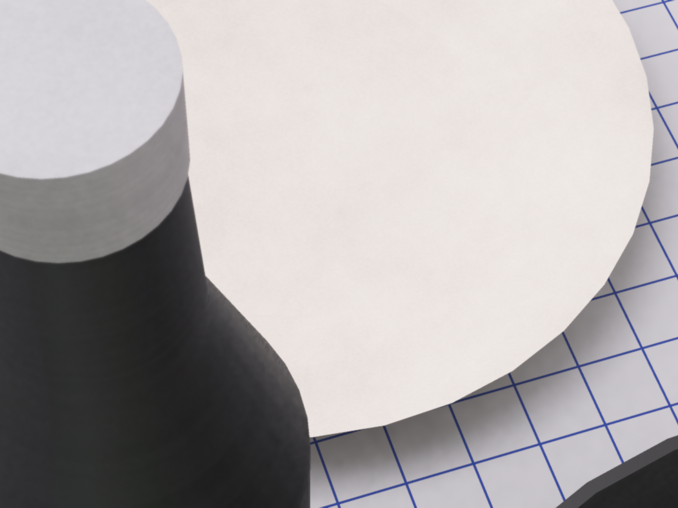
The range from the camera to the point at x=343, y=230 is 47.4 centimeters.
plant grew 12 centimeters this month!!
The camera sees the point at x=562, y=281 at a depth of 45.2 centimeters.
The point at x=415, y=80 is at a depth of 50.1 centimeters.
